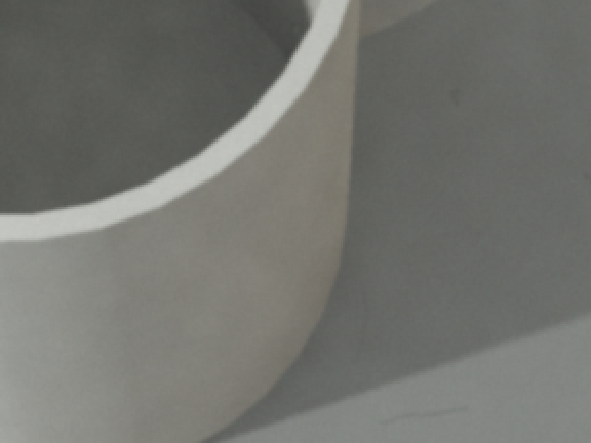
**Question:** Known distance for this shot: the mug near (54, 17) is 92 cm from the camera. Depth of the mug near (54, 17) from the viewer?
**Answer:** In camera coordinates, the mug near (54, 17) has a depth of 92 cm.

